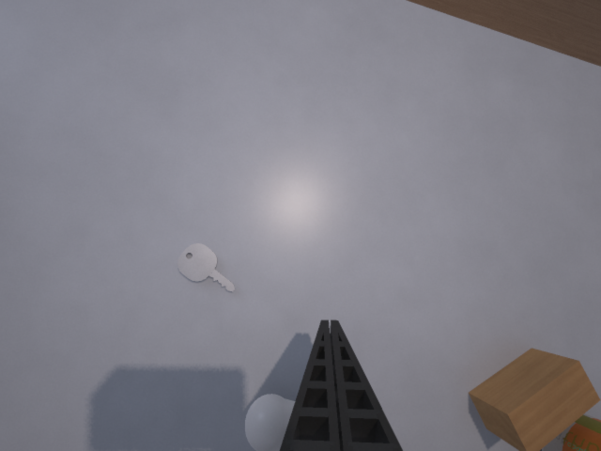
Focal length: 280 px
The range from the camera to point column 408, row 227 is 216 mm.
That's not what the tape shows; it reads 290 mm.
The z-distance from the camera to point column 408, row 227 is 290 mm.
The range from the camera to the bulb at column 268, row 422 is 205 mm.
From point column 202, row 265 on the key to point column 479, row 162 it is 317 mm.
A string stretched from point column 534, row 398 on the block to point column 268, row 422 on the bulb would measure 222 mm.
